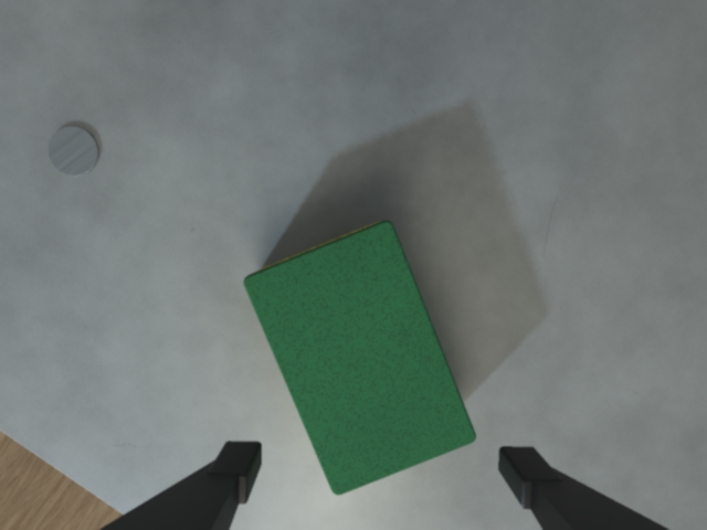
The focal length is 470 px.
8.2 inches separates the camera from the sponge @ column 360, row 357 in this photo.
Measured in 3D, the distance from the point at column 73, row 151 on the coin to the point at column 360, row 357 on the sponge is 6.8 inches.
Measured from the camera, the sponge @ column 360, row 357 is 8.2 inches away.
